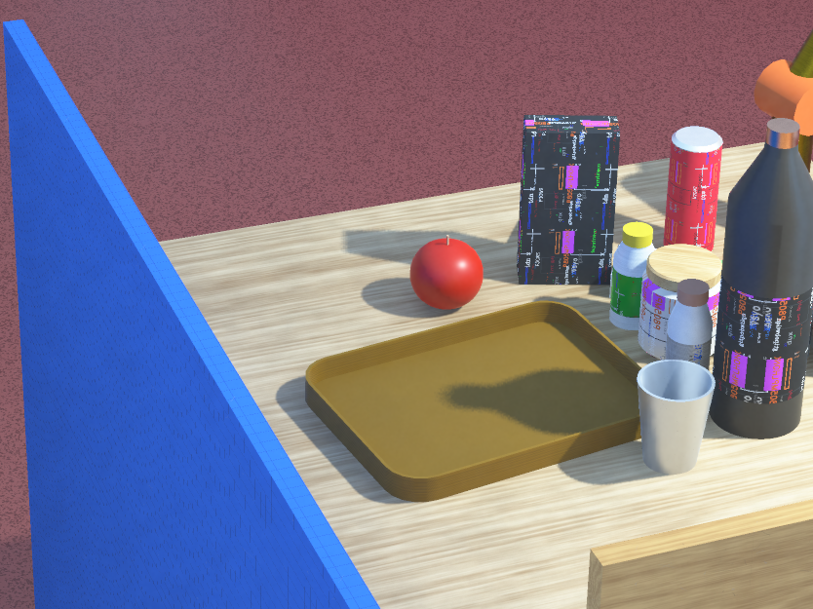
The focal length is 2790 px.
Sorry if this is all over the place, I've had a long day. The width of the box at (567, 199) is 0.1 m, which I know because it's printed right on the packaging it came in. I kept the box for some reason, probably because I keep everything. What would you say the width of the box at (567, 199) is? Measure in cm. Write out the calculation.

Physical size ≈ 10.0 cm (as stated)
So the width is 10.0 cm.
